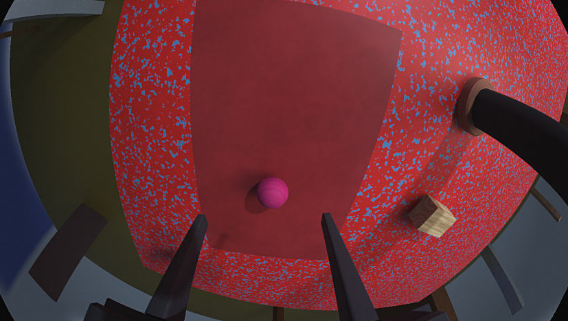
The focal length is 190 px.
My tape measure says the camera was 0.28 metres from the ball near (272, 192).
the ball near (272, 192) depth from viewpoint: 0.28 metres.
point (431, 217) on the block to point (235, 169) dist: 0.399 metres.
